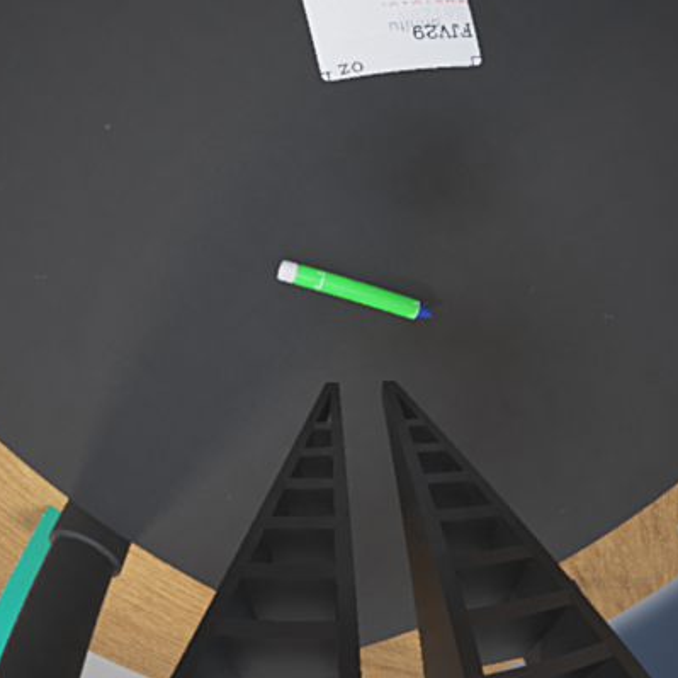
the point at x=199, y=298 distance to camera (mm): 233
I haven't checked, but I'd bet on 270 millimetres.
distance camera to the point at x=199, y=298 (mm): 233
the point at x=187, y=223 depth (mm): 212
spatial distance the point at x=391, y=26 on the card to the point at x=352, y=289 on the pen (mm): 149
